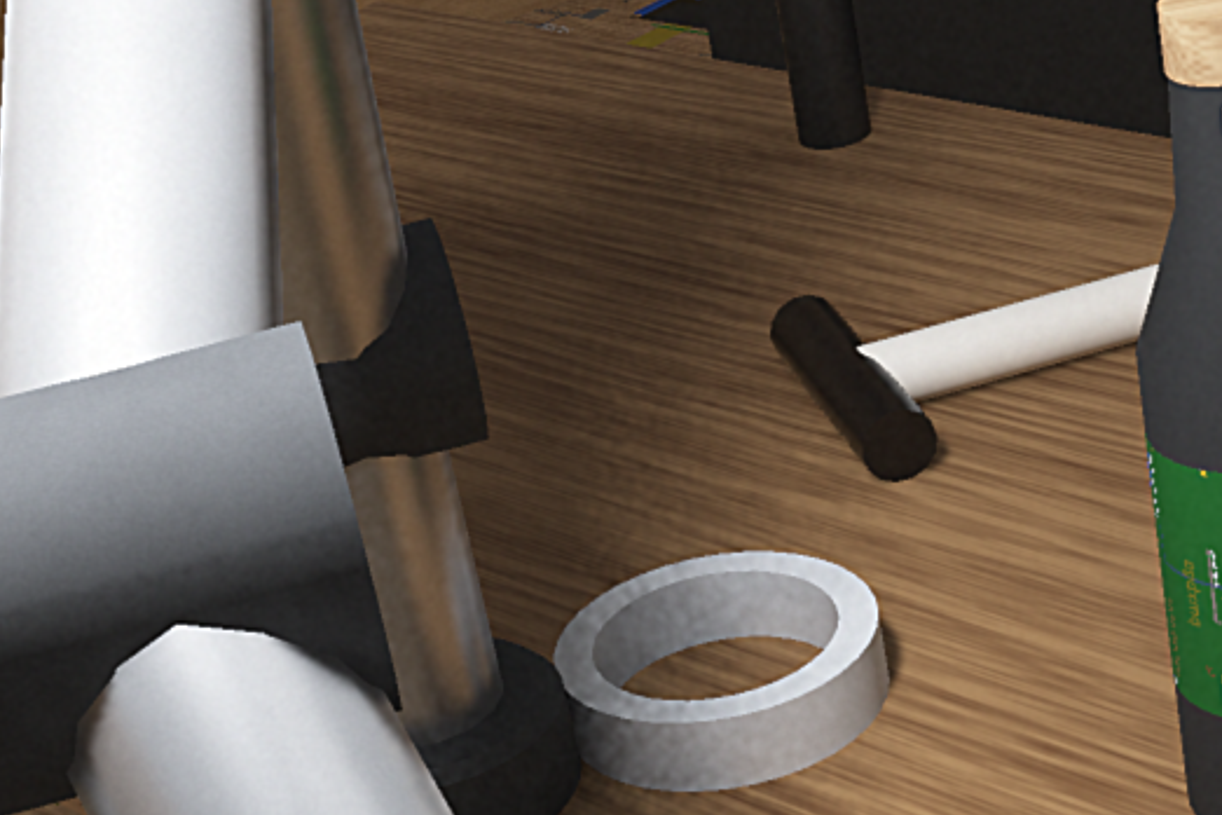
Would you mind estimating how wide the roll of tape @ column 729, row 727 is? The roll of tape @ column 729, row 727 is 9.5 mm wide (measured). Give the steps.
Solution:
9.5 mm can't be right, so I'll go by the picture.
Distance from the camera: about 95.6 cm
Opposite edges: (568, 697), (884, 644)
Apparent size = sqrt((884 - 568)^2 + (697 - 644)^2) = 320 px
Focal length: about 3210 px
True size = distance from the camera * apparent size / focal length = 95.6 * 320 / 3210 = 9.5 cm
